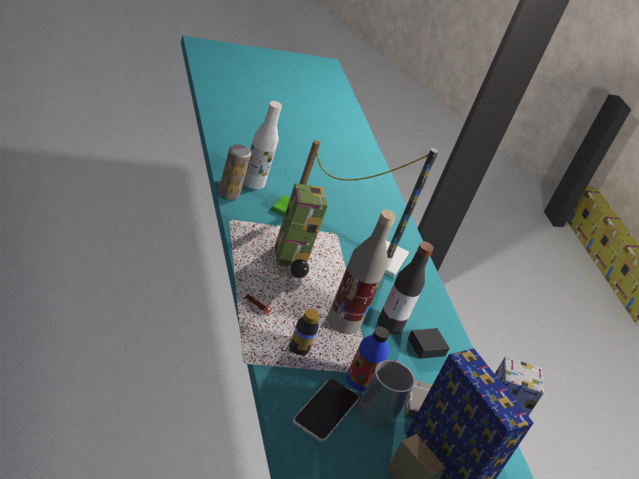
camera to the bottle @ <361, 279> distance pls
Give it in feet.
about 5.7 feet
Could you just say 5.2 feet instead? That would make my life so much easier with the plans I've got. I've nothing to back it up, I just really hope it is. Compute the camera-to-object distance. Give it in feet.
about 5.7 feet
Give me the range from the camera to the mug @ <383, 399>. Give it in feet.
about 5.3 feet
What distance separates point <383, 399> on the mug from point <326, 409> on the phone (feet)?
about 0.4 feet
